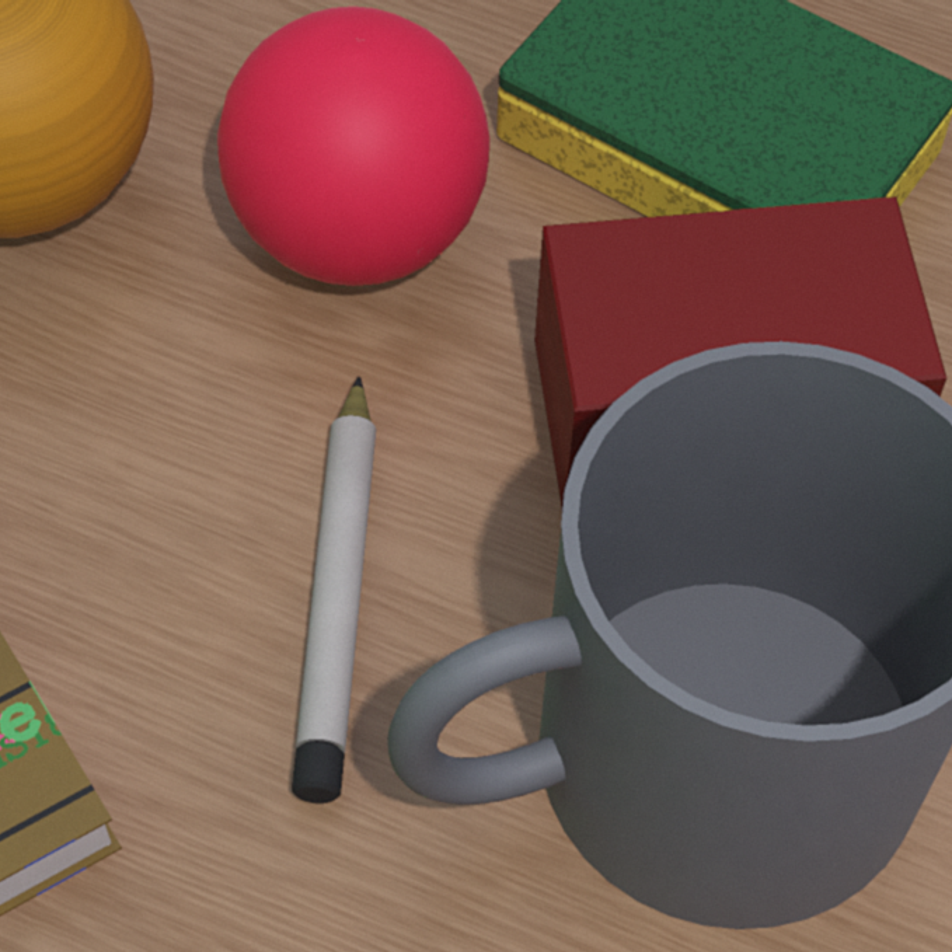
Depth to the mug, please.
It's about 484 mm away.
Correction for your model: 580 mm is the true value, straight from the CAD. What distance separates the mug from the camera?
That's given as 580 mm.
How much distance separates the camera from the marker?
The camera is 568 mm from the marker.
